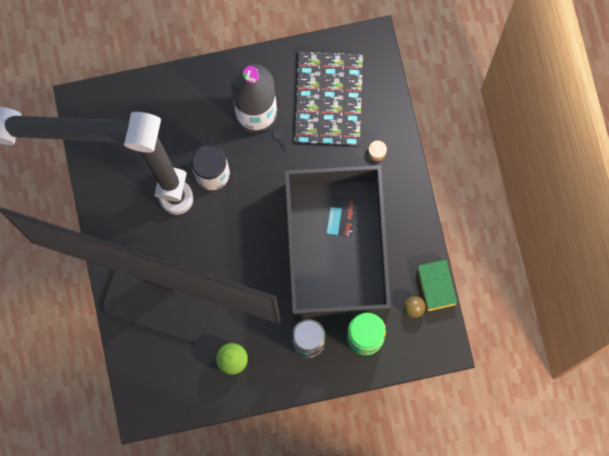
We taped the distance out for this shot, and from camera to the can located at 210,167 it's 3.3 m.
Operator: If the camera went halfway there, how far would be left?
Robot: 1.65 m.
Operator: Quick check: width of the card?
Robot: ~0.06 m.
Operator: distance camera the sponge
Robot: ~3.33 m.
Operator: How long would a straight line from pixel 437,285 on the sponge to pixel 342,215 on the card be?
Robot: ~0.26 m.
